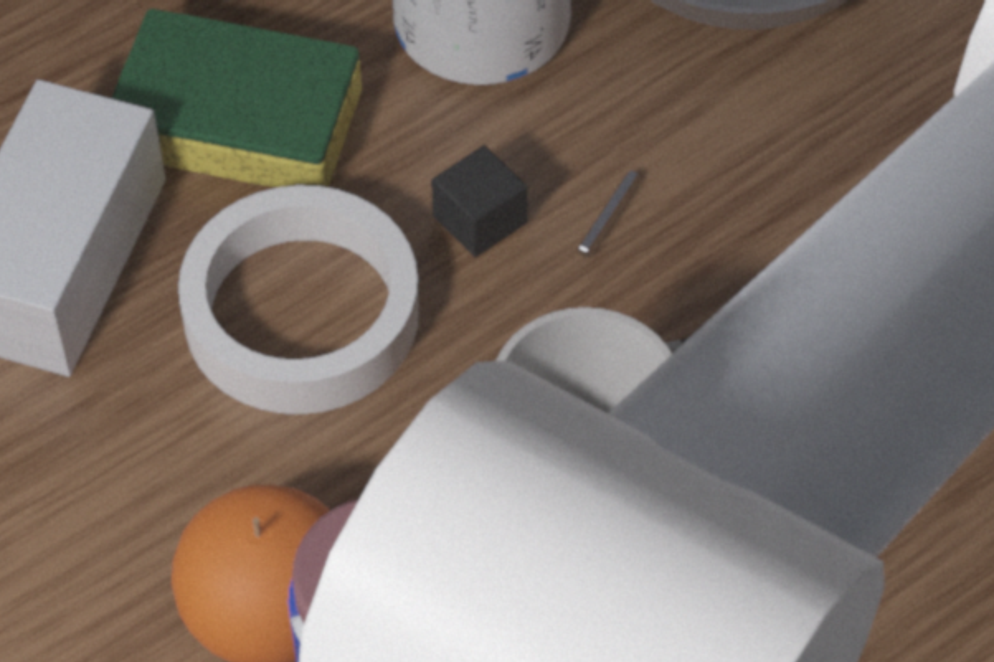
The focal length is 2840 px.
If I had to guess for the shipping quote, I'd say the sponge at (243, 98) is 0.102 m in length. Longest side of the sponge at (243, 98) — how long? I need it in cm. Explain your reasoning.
Depth ≈ 121.1 cm
Opposite edges: (120, 79), (348, 123)
Size in the image = √((348 − 120)² + (123 − 79)²) = 232 px
Physical size = depth × size in the image / focal length = 121.1 × 232 / 2840 = 9.9 cm
